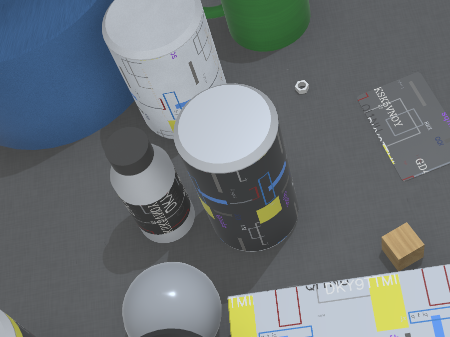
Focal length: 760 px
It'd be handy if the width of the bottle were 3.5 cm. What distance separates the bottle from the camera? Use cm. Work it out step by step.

Actual span ≈ 4.2 cm
Edge pixels: (120, 198), (175, 170)
Span in the image = sqrt((175 - 120)^2 + (198 - 170)^2) = 62 px
Distance from the camera = focal length * actual span / span in the image = 760 * 4.2 / 62 = 51.5 cm
